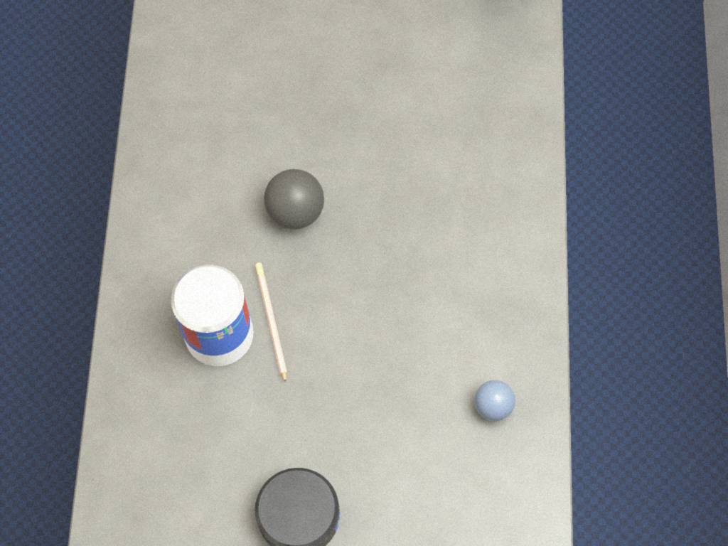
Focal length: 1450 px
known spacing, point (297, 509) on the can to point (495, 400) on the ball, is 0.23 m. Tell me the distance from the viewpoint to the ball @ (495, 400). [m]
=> 1.49 m
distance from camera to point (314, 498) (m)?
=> 1.46 m
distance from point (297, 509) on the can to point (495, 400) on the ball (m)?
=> 0.23 m
